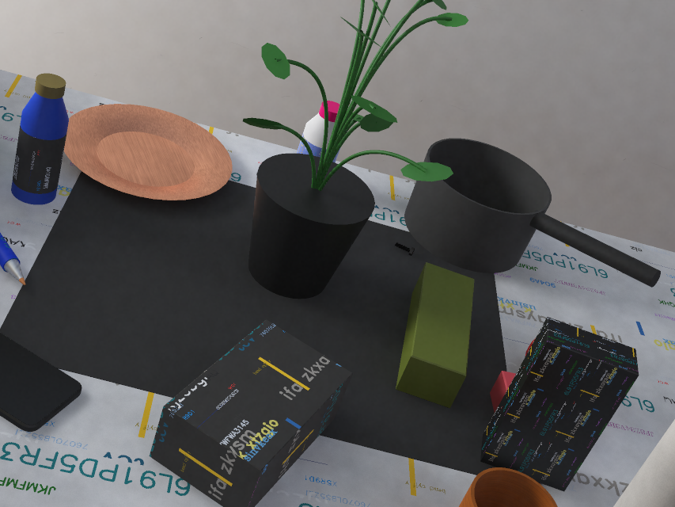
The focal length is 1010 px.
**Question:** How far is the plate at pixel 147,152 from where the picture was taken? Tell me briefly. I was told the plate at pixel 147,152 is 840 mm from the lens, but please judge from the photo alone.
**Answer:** Roughly 1262 mm from the viewpoint.

